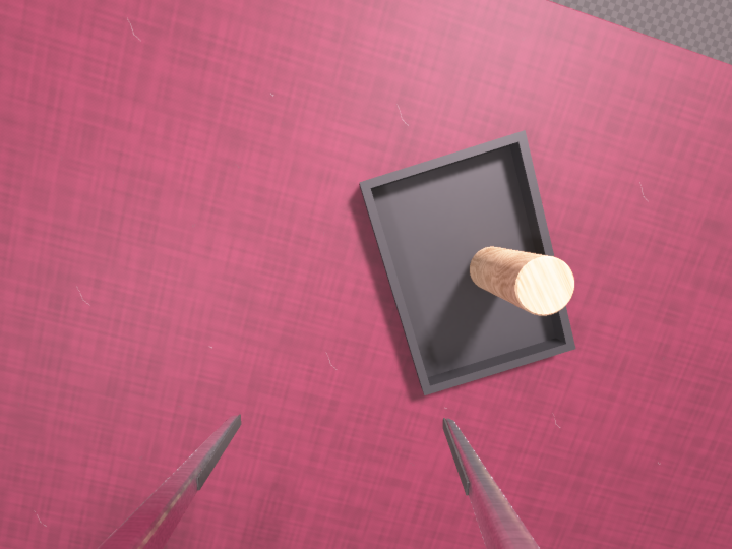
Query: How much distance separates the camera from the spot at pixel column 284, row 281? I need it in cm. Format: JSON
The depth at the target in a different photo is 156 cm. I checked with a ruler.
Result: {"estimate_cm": 31}
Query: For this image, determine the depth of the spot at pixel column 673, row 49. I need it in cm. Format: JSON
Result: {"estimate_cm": 29}
